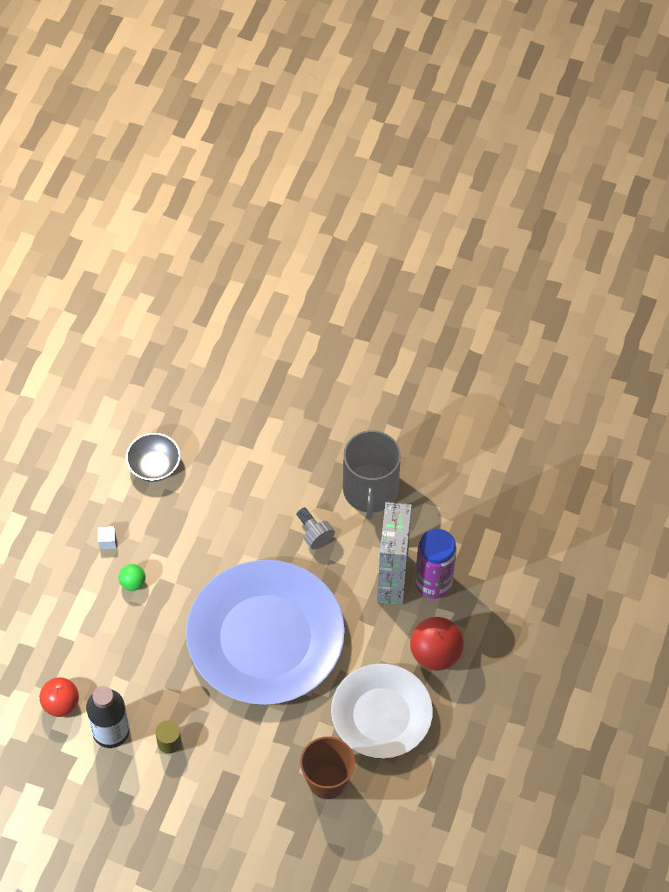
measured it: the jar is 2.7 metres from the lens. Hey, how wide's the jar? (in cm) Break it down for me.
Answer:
Depth = 270.0 cm (your figure)
Edges: (416, 561), (454, 565)
Size in pixels = sqrt((454 - 416)**2 + (565 - 561)**2) = 38 px
Focal length ~ 2080 px
Real size = depth * size in pixels / focal length = 270.0 * 38 / 2080 = 4.9 cm
